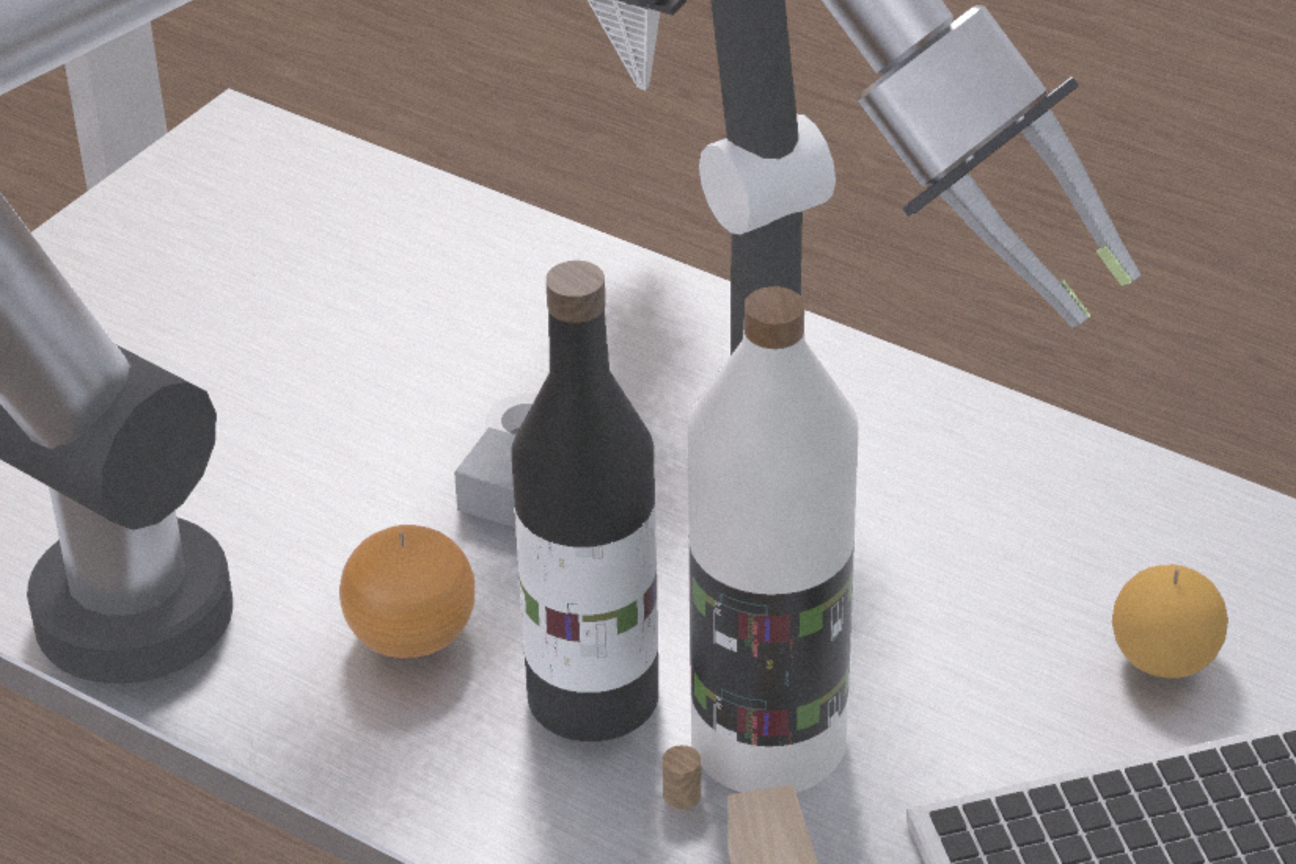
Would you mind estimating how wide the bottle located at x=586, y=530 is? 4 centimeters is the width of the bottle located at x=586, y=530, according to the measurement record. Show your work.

True span: about 4.0 cm (your figure)
No estimate is needed, so the answer is 4.0 cm.
